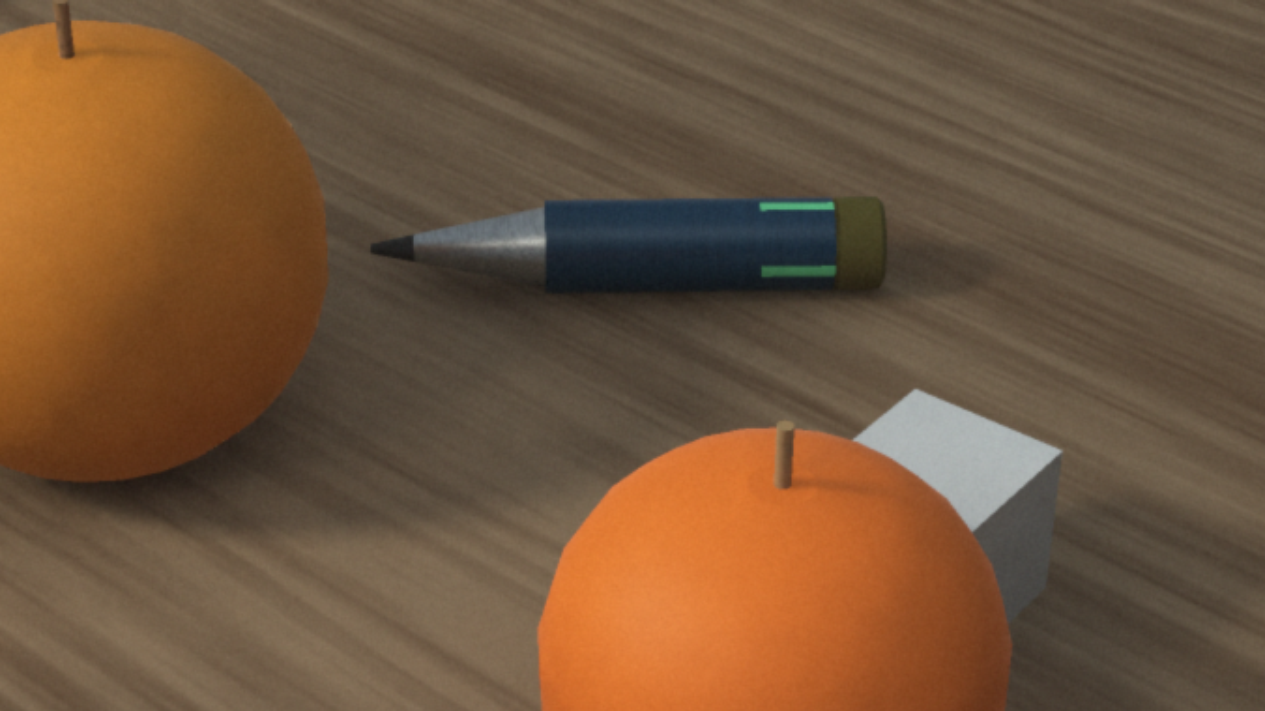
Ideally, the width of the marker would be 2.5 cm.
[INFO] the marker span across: 1.8 cm
